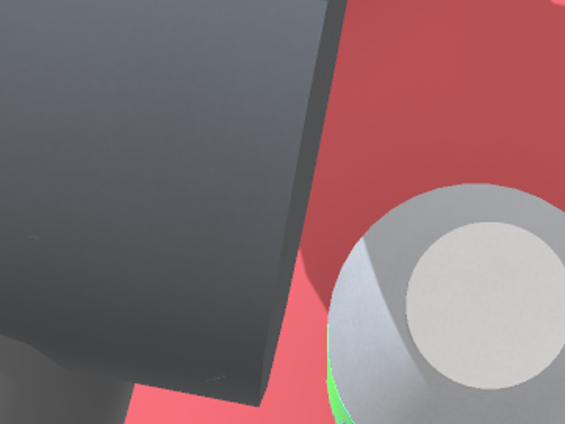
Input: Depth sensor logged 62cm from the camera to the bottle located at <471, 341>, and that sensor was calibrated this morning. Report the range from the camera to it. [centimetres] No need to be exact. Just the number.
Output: 62
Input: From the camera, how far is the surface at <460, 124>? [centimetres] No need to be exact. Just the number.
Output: 81
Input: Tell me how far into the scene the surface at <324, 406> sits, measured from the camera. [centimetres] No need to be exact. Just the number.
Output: 80
